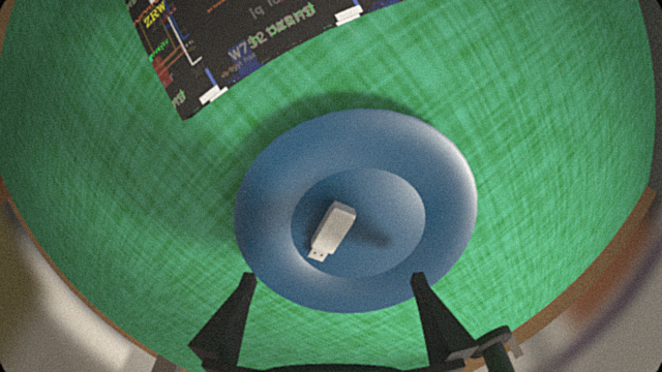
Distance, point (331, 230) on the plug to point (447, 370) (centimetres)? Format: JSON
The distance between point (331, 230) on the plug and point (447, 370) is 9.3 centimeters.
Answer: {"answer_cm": 9.3}
